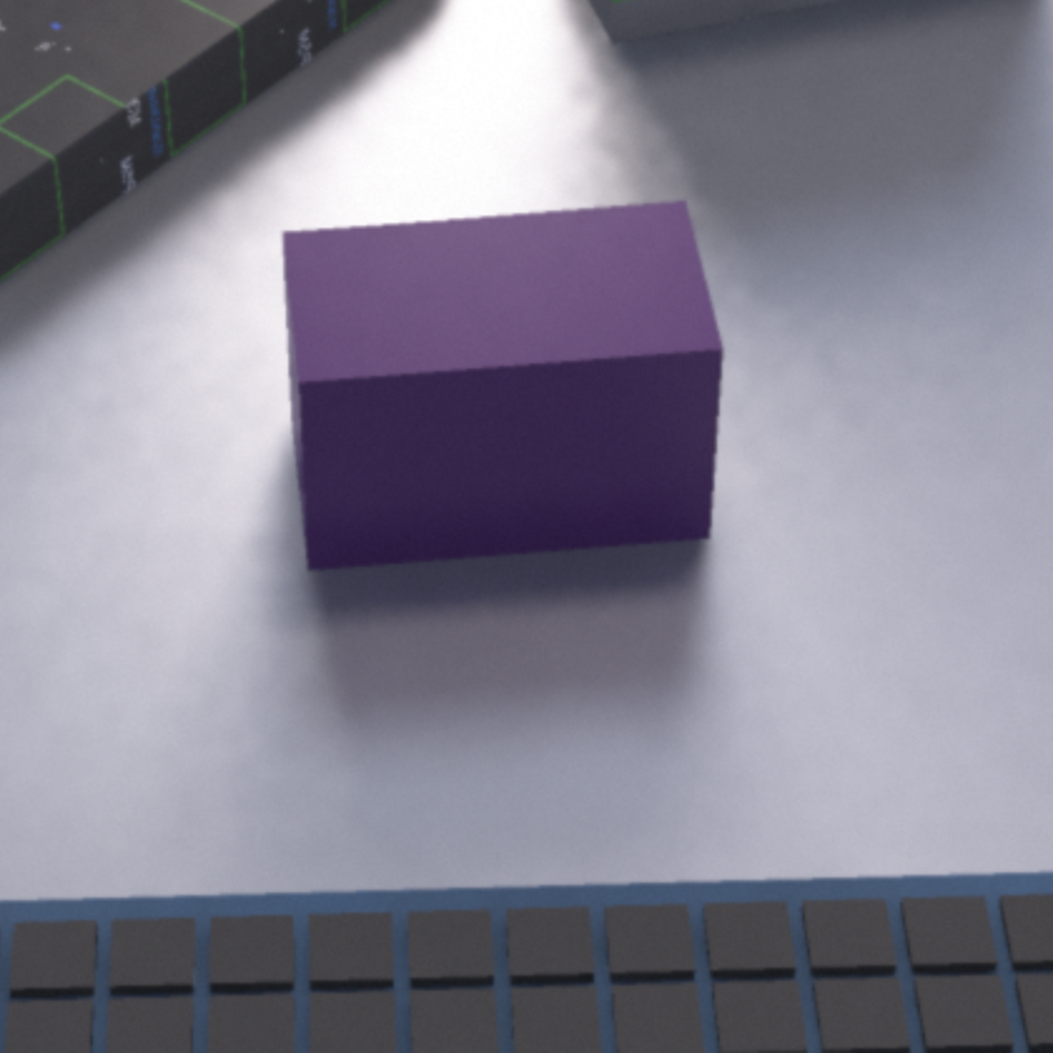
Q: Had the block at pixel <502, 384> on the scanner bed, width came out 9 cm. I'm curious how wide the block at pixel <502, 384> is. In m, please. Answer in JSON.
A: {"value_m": 0.09}
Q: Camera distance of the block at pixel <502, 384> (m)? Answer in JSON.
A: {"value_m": 0.703}
